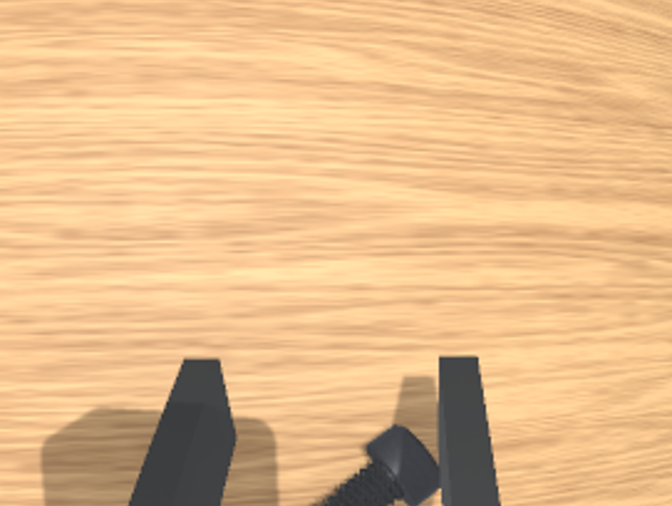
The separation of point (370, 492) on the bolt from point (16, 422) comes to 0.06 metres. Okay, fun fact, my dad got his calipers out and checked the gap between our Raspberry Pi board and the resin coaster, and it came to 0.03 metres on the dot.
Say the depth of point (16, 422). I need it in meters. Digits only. 0.102
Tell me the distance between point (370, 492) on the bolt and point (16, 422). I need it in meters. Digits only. 0.06
